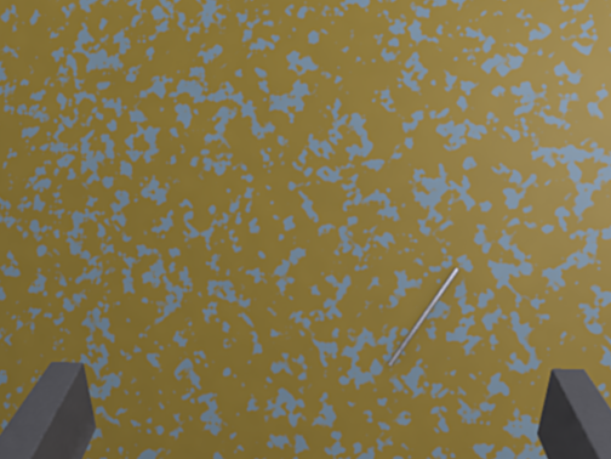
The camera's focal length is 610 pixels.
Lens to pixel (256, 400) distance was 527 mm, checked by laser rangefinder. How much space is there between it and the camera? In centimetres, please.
52.7 cm.
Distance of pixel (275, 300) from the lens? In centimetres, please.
52.9 cm.
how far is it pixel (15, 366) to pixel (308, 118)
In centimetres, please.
35.8 cm.
